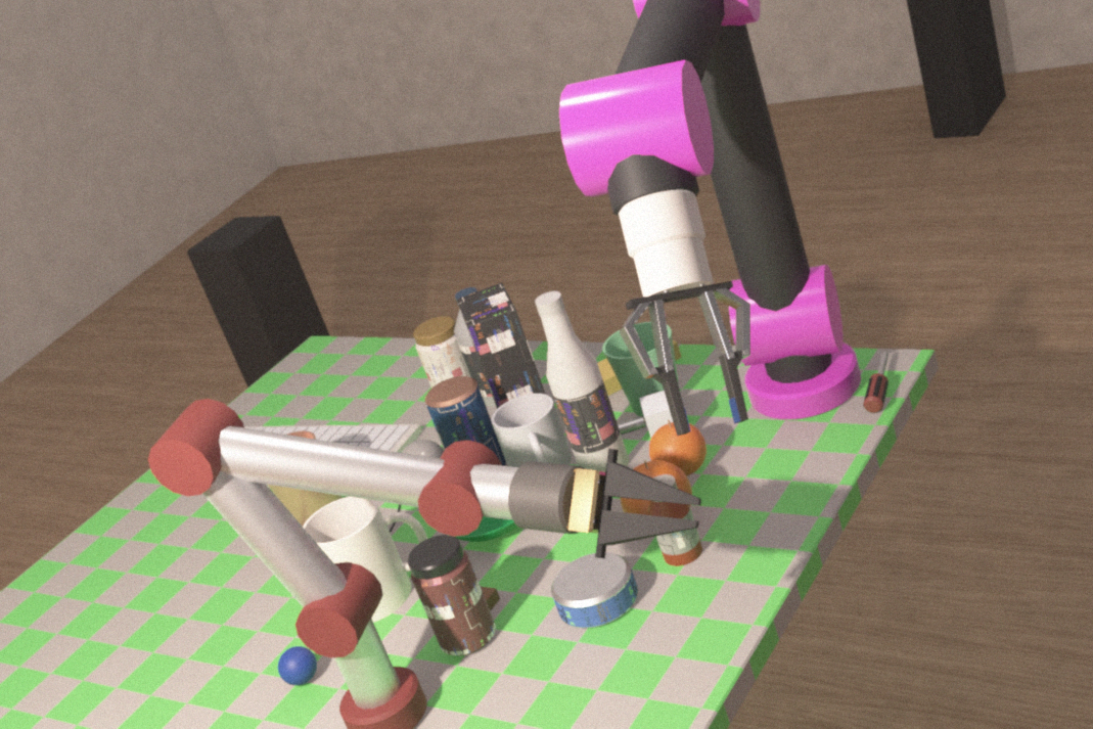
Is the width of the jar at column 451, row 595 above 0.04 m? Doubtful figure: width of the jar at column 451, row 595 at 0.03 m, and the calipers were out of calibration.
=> yes
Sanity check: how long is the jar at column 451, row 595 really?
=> 0.12 m
